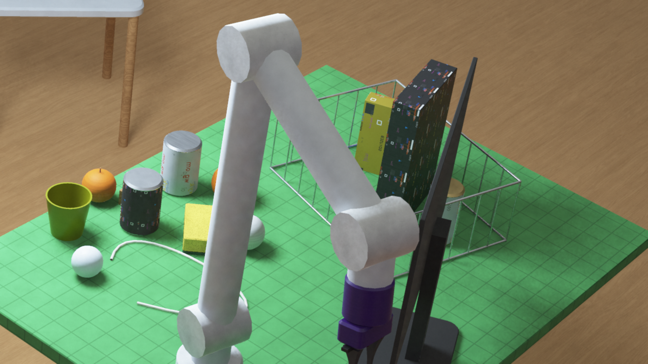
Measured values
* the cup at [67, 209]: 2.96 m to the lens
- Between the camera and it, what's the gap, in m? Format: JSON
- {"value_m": 2.96}
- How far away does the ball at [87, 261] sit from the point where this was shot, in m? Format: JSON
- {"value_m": 2.9}
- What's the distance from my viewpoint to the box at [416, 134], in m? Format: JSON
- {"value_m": 3.04}
